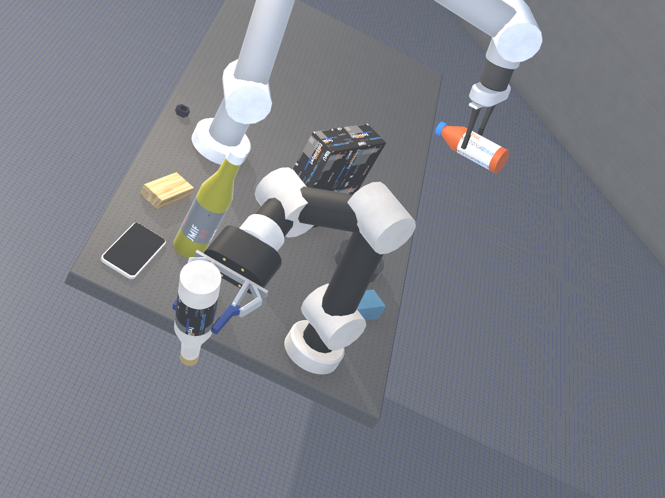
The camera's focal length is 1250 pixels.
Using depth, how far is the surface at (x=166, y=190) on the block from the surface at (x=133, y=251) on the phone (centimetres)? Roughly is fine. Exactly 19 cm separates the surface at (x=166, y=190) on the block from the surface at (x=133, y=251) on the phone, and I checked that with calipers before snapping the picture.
You said it's 19 cm.
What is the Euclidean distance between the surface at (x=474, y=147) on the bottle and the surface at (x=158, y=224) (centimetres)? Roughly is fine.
Straight line: 72 cm.
